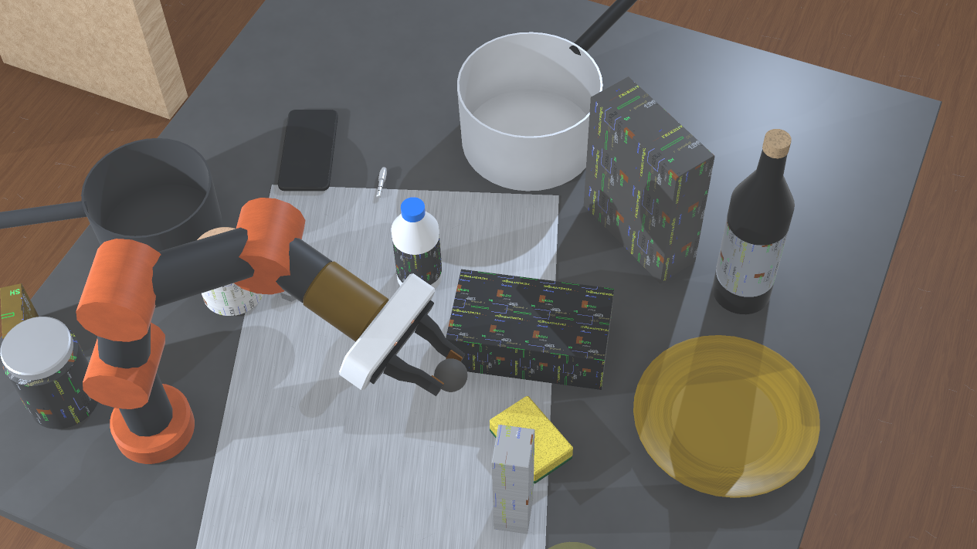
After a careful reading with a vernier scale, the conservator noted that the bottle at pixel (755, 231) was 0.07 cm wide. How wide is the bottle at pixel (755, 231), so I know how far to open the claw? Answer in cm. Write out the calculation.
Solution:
0.07 cm can't be right, so I'll go by the picture.
Distance ≈ 156.6 cm
Opposite edges: (727, 213), (787, 229)
Size in pixels = √((787 - 727)² + (229 - 213)²) = 62 px
Focal length ≈ 1310 px
True size = distance × size in pixels / focal length = 156.6 × 62 / 1310 = 7.4 cm
